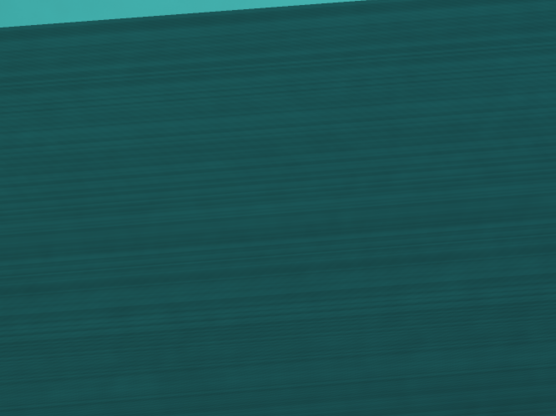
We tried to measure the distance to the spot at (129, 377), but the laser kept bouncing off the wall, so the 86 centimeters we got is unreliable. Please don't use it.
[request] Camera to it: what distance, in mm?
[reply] around 898 mm
